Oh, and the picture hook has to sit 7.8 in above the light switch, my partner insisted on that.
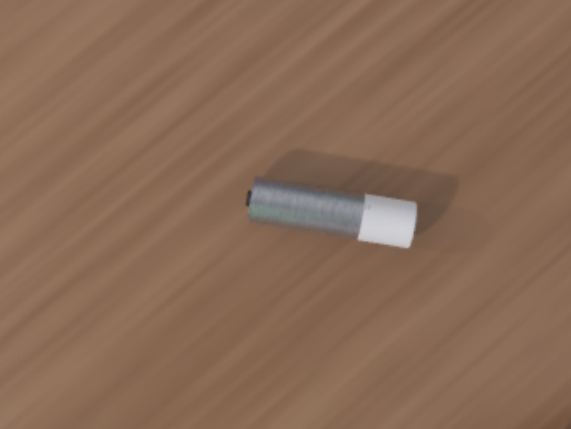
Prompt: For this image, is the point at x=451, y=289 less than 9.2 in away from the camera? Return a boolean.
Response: False

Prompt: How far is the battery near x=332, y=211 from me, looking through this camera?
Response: Approximately 12.6 in.

